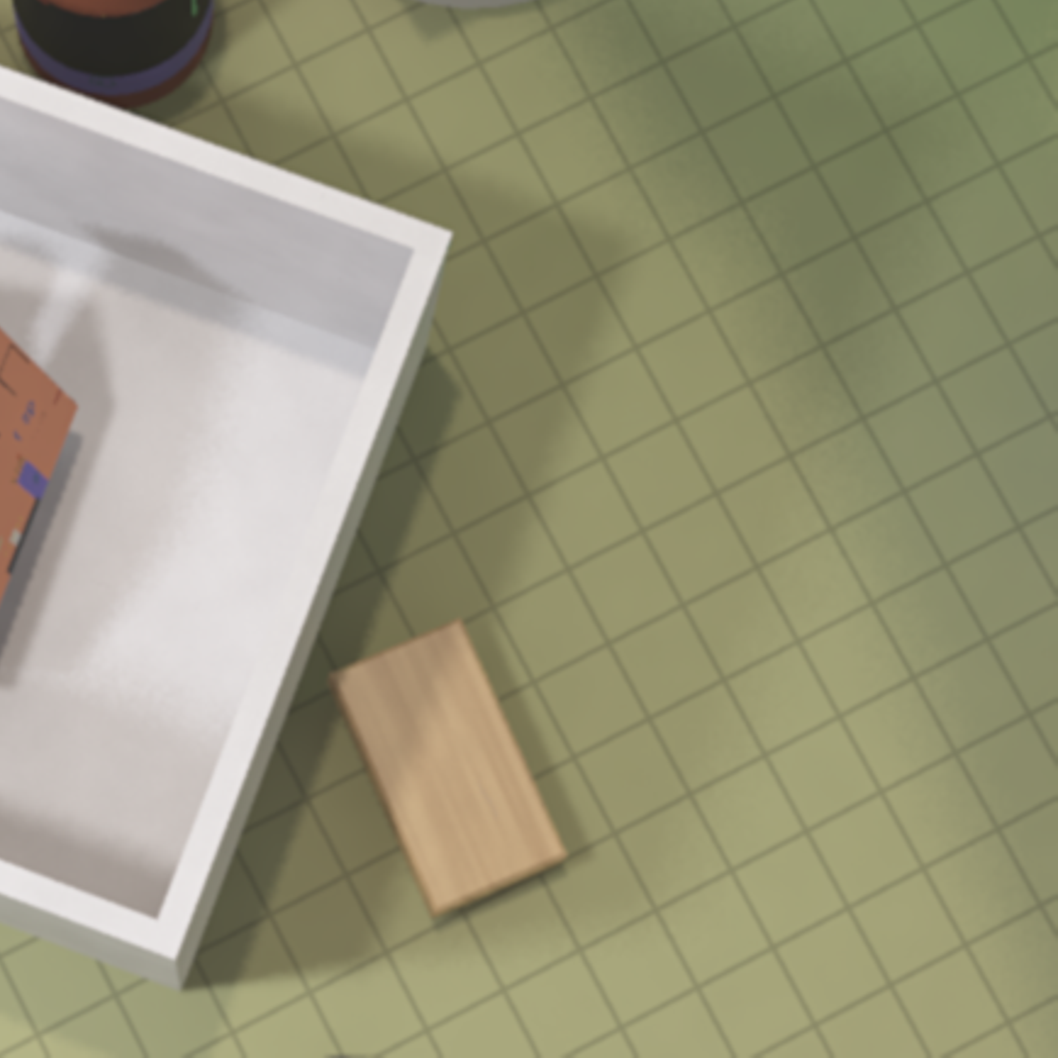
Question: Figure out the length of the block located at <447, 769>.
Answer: 7 centimeters

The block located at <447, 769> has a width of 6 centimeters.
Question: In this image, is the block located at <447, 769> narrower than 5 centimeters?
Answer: nope

